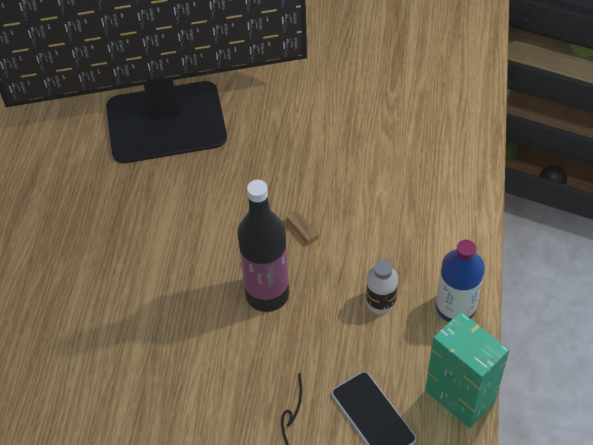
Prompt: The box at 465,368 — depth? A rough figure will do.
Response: Maybe 5 feet.

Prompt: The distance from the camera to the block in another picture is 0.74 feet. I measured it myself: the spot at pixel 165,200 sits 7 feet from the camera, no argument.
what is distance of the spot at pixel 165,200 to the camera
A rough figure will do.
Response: The answer is 7 feet.

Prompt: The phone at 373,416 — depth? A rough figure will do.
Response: The camera is 6 feet from the phone at 373,416.

